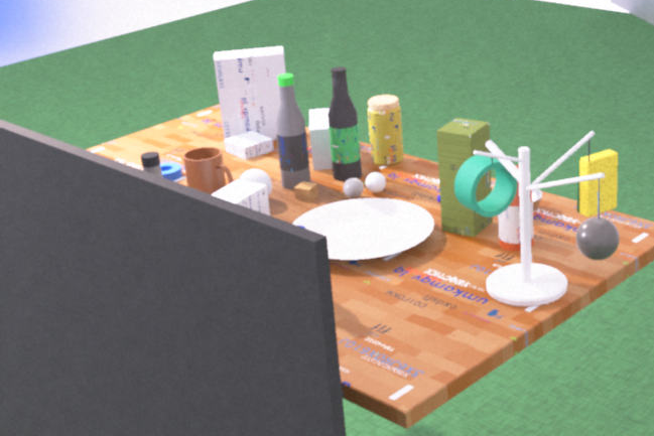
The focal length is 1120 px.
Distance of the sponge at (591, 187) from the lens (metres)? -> Estimated at 1.85 m.
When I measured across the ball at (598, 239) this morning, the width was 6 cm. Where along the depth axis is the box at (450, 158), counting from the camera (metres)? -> 1.97 m.
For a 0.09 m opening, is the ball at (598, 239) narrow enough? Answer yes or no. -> yes
